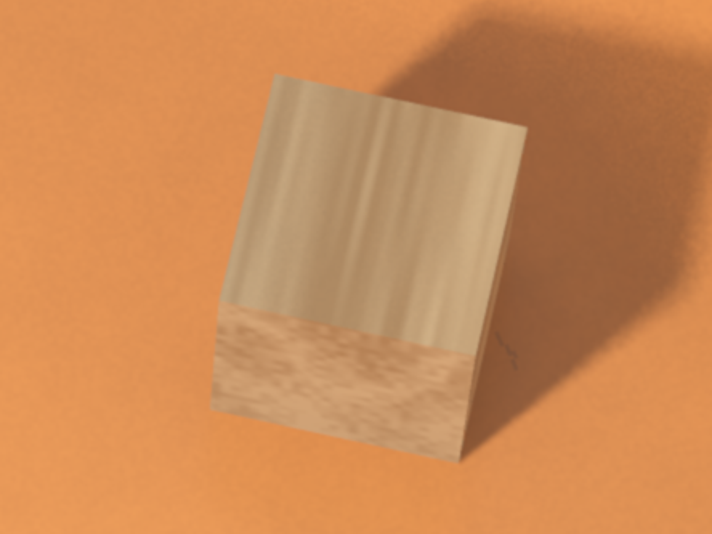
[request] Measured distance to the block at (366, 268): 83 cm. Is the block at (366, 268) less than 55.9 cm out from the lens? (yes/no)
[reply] no
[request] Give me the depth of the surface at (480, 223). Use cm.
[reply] 83.3
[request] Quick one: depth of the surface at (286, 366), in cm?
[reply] 83.9
